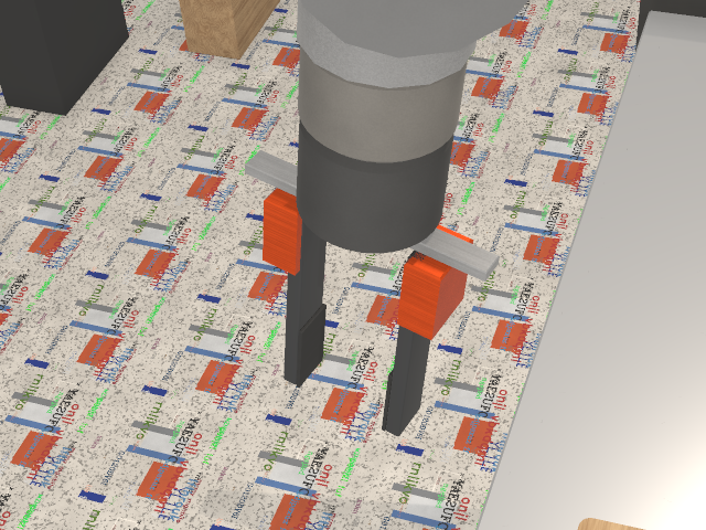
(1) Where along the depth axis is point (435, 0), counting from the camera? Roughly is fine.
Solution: That's 0.45 metres.
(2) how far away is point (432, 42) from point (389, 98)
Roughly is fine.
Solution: ~0.04 metres
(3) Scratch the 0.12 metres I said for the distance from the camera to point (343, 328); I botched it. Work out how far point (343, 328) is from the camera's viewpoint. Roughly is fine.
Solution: 2.3 metres, roughly.
